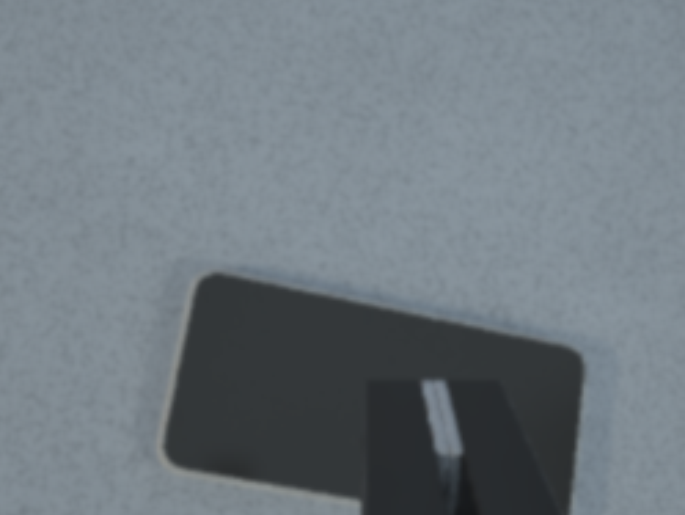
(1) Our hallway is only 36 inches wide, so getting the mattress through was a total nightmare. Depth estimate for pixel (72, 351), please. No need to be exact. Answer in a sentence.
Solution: The distance between the lens and pixel (72, 351) is 12 inches.
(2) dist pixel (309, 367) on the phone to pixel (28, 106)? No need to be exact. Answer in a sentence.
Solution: The segment joining pixel (309, 367) on the phone and pixel (28, 106) has a length of 5 inches.
